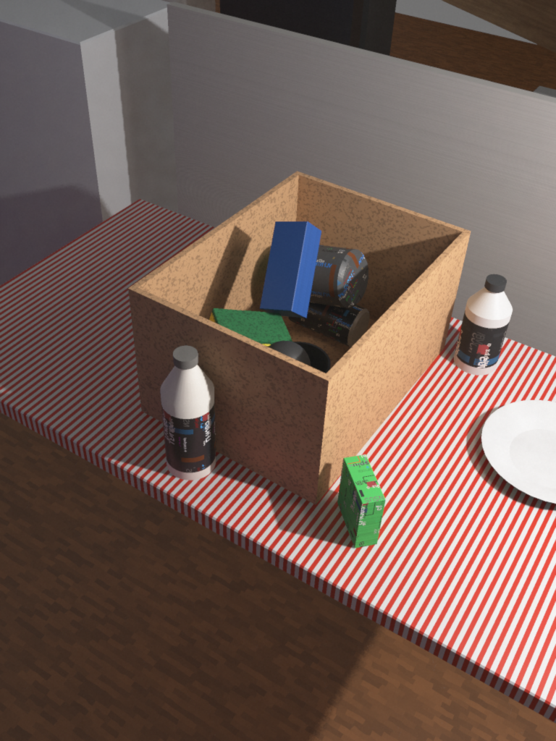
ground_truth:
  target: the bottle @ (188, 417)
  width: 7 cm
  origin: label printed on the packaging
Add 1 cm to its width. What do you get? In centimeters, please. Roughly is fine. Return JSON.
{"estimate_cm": 8}
